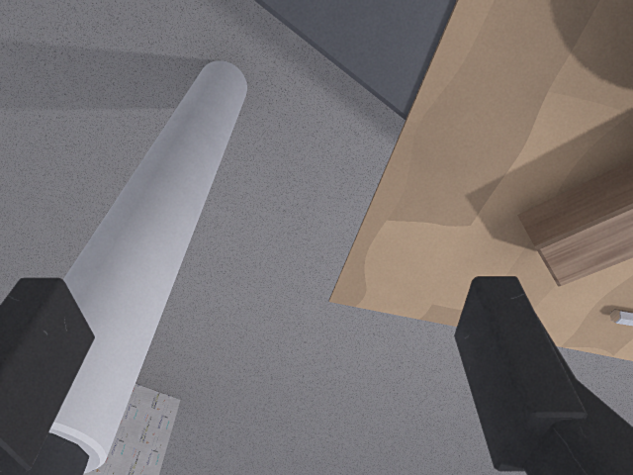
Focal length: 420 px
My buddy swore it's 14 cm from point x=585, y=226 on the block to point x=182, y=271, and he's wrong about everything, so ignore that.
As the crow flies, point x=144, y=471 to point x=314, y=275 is 85.4 cm.
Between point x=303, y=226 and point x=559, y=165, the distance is 85.9 cm.
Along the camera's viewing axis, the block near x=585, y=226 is 15.2 cm out.
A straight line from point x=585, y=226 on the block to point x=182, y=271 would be 107.2 cm long.
